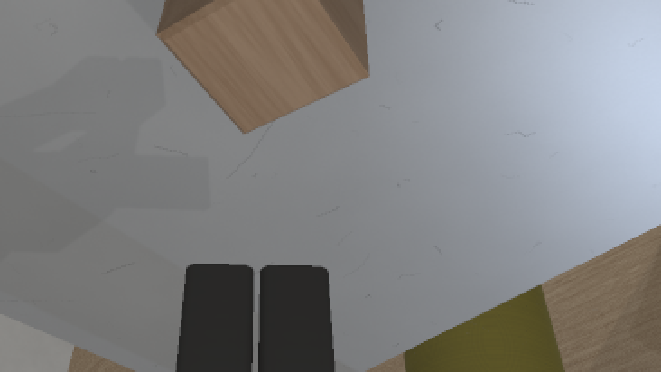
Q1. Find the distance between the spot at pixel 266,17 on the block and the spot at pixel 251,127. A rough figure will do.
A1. The 3D distance between the spot at pixel 266,17 on the block and the spot at pixel 251,127 comes to 1 inch.

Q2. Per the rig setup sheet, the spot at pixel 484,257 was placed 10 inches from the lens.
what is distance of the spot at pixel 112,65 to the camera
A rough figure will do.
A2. The distance from the camera to the spot at pixel 112,65 is 7 inches.

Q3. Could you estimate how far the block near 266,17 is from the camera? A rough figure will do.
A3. The range from the camera to the block near 266,17 is 6 inches.

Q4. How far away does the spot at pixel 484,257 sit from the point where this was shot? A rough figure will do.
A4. Along the camera's viewing axis, the spot at pixel 484,257 is 10 inches out.

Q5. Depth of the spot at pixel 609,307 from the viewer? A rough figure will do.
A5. Along the camera's viewing axis, the spot at pixel 609,307 is 77 inches out.

